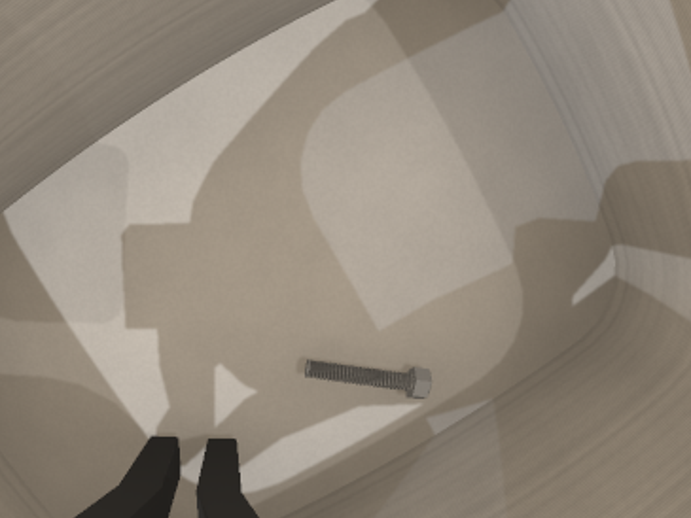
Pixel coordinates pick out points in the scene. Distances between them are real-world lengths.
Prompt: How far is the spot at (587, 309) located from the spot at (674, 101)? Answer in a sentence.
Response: It comes to 5.9 cm.

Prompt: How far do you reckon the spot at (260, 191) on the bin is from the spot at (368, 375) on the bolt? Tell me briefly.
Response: Around 4.4 cm, point to point.

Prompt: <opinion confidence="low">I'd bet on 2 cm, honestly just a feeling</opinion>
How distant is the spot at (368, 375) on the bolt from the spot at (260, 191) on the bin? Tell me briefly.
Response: Estimated: 4.4 cm.

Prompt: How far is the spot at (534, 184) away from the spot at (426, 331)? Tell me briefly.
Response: Straight line: 4.1 cm.

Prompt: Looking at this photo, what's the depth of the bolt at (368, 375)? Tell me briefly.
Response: 10.4 cm.

